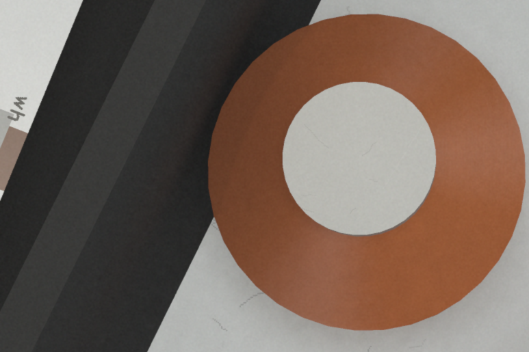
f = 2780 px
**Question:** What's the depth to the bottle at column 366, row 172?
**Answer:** Approx. 542 mm.

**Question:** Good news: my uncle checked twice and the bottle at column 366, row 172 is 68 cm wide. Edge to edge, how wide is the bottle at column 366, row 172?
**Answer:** That 68 cm doesn't fit this picture. I'd estimate 68 mm.

